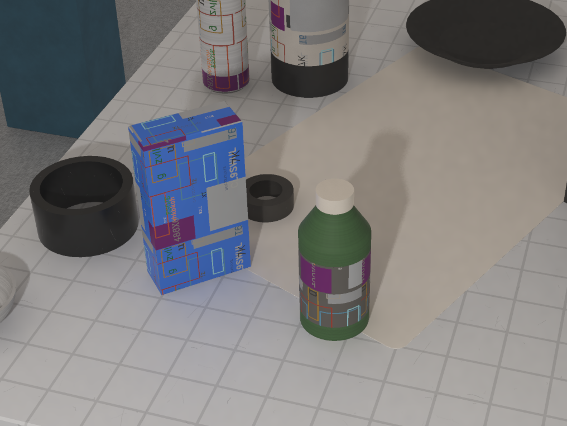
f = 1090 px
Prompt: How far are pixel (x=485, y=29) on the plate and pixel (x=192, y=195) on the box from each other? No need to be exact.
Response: About 0.57 m

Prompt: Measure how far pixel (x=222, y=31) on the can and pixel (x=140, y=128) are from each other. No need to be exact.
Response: About 0.32 m

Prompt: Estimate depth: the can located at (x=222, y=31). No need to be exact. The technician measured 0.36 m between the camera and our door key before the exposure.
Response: About 1.18 m

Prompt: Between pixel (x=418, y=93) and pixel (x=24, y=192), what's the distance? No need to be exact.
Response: About 1.62 m

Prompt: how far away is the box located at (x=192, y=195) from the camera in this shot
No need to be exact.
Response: About 0.91 m

